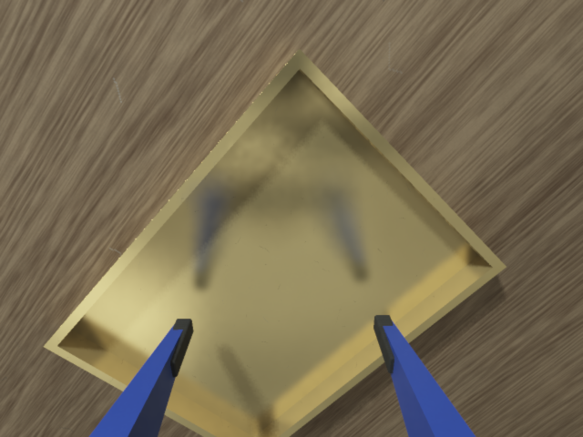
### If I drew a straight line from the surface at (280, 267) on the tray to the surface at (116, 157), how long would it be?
8 centimeters

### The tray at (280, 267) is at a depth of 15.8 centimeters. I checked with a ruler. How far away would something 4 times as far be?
63.2 centimeters

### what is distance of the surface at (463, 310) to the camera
17.5 centimeters

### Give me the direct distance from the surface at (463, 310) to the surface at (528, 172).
7.1 centimeters

